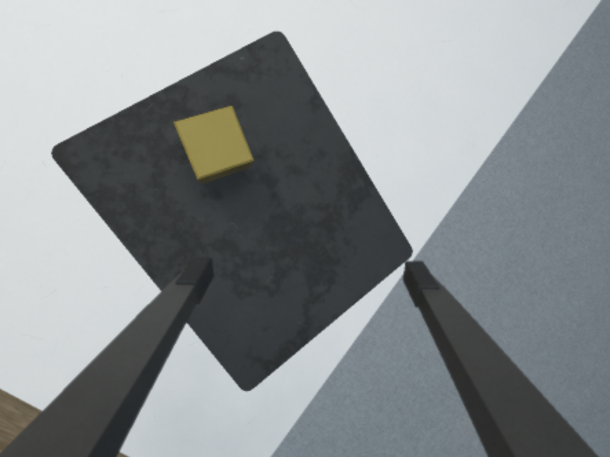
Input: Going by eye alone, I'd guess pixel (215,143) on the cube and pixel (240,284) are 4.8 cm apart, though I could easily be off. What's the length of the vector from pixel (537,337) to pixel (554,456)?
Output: Looks like 160.6 cm.
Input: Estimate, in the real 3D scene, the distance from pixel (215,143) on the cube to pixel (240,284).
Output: ~12.3 cm
